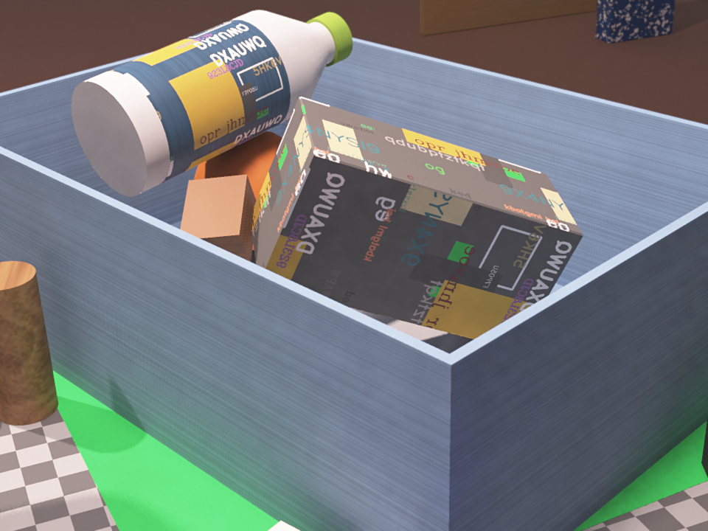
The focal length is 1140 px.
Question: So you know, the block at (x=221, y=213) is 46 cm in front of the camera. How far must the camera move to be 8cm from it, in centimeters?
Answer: 38

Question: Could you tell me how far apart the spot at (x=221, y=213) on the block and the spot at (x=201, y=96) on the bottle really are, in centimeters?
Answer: 6.3

